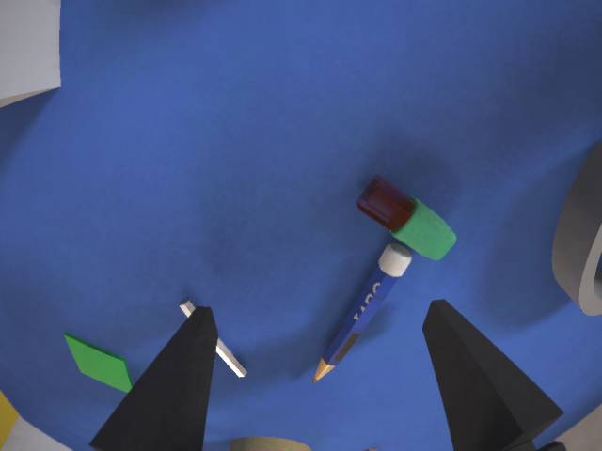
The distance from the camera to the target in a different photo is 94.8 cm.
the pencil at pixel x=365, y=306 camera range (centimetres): 10.8
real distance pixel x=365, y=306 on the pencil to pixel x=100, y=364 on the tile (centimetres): 17.8
